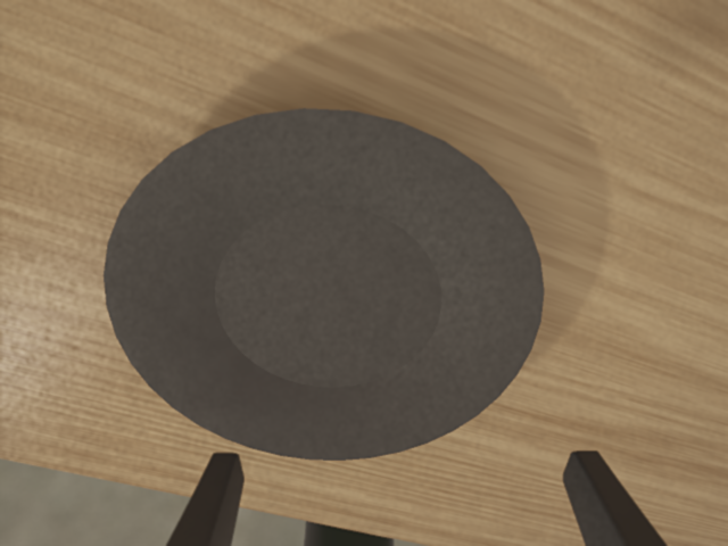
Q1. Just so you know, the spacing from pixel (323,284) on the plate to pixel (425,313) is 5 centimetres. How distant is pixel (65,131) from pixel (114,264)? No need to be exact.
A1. Approx. 5 centimetres.

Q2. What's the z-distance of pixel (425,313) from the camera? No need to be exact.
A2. Approx. 21 centimetres.

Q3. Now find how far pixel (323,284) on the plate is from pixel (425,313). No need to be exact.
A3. 5 centimetres.

